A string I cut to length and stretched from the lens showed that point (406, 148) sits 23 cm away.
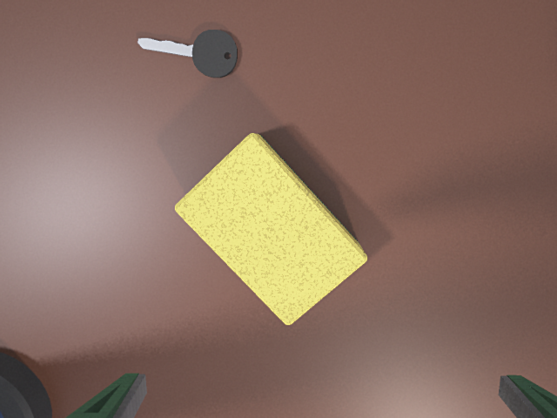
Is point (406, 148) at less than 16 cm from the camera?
No
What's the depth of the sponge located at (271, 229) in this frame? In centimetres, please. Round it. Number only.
21
